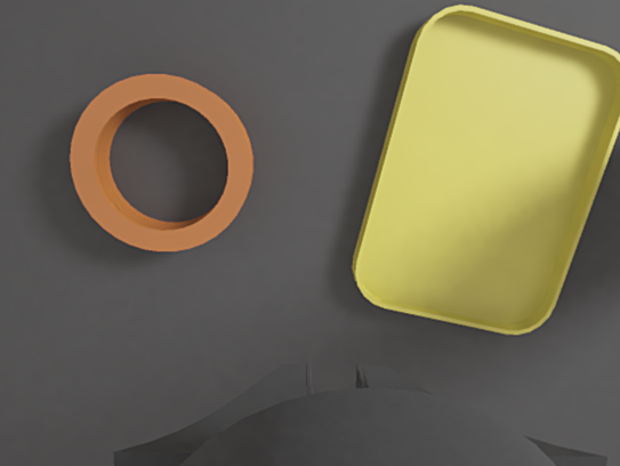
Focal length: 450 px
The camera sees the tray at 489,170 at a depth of 295 mm.
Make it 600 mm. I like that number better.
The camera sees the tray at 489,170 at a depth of 295 mm.
